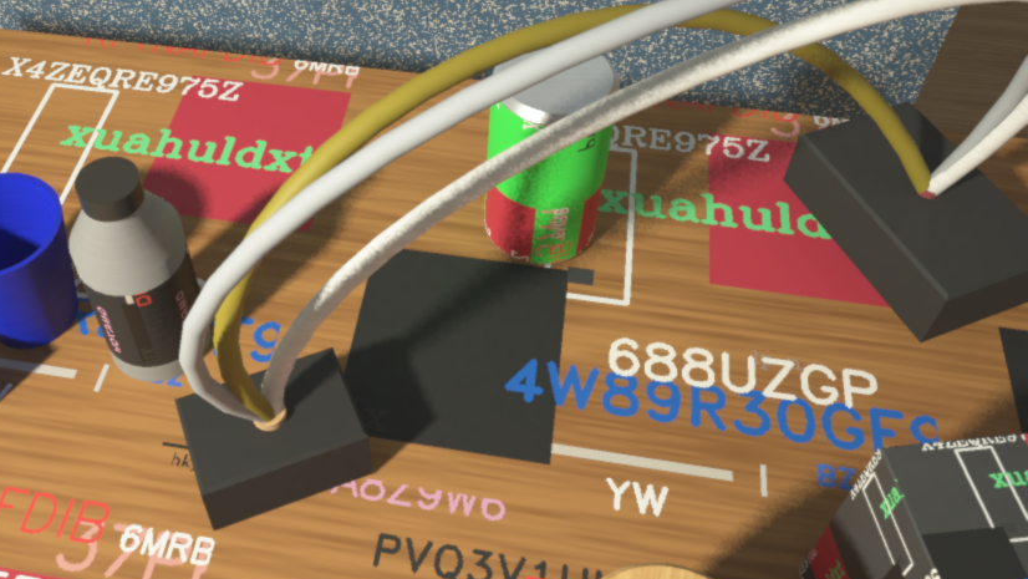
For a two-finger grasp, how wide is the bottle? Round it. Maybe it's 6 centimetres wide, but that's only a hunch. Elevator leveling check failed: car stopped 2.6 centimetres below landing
5 centimetres
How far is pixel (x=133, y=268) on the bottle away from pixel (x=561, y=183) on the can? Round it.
23 centimetres
